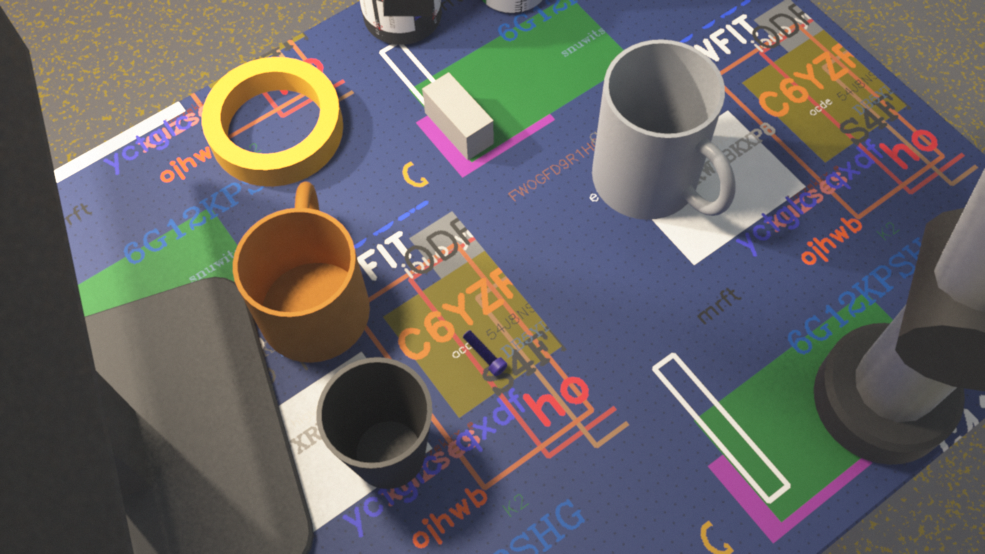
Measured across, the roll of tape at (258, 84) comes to 10.1 cm.
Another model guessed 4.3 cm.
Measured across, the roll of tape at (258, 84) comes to 10.1 cm.
